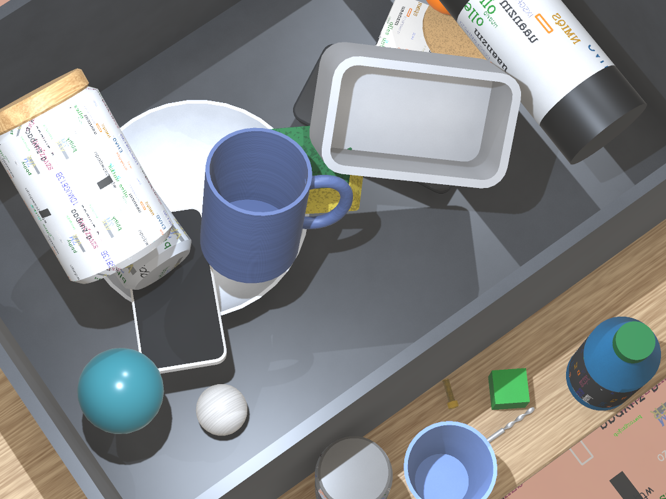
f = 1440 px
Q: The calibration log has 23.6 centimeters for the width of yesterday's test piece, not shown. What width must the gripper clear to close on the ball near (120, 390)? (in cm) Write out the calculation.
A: Distance ≈ 110.4 cm
Opposite edges: (77, 390), (163, 390)
Size in pixels = 163 - 77 = 86 px
Physical size = distance * size in pixels / focal length = 110.4 * 86 / 1440 = 6.6 cm
